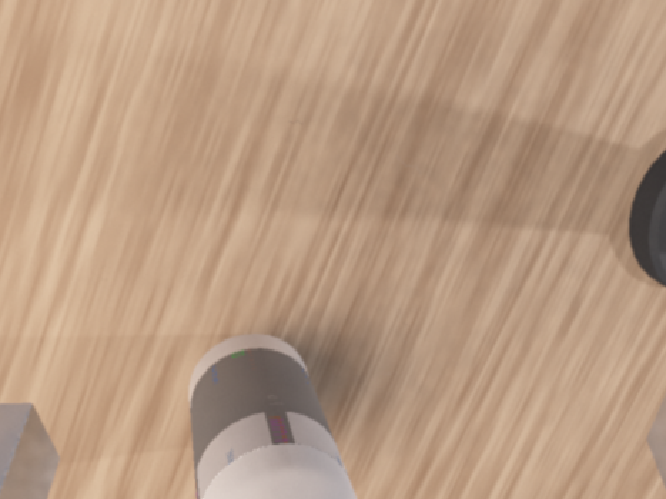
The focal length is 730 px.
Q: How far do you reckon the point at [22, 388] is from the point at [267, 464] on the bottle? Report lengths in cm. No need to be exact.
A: That's roughly 14 cm.
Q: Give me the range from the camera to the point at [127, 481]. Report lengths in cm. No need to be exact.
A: Estimated at 36 cm.
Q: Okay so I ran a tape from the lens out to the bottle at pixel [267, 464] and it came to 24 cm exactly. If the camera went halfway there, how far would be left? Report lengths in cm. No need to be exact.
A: That would be 12 cm.
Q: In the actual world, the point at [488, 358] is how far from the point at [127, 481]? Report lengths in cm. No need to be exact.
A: It comes to 18 cm.
